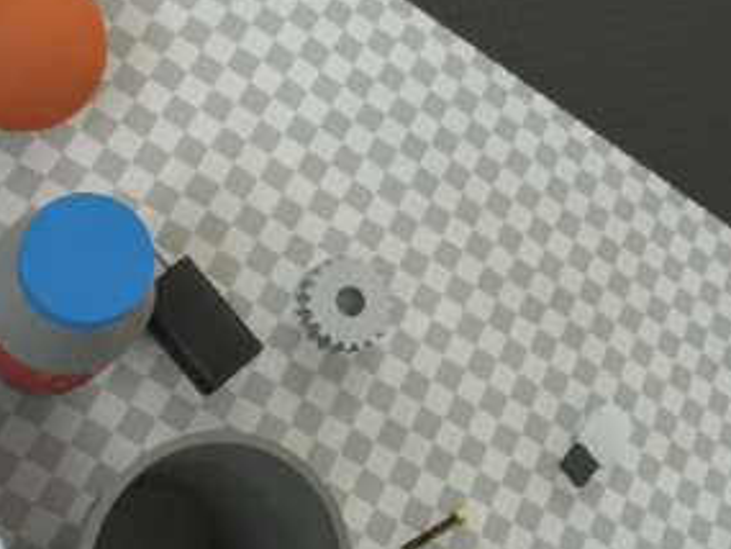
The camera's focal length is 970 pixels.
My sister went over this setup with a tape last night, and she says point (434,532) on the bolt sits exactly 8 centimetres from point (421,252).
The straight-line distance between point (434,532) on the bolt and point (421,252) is 8 centimetres.
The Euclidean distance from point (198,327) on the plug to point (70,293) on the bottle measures 8 centimetres.
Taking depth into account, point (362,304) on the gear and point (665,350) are 11 centimetres apart.
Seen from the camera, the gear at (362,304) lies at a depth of 27 centimetres.
